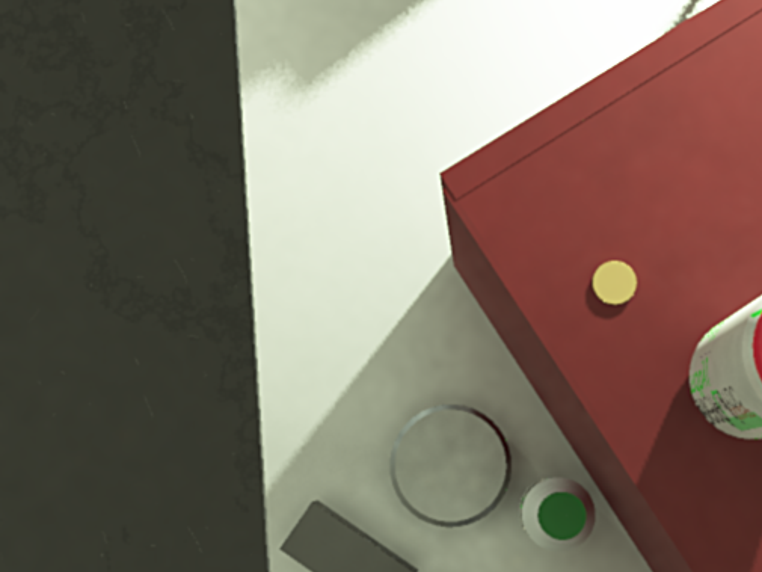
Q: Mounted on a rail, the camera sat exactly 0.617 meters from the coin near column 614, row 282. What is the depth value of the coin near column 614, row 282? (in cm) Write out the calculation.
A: Distance from the camera ≈ 61.7 cm (as stated)
No estimate is needed, so the answer is 61.7 cm.
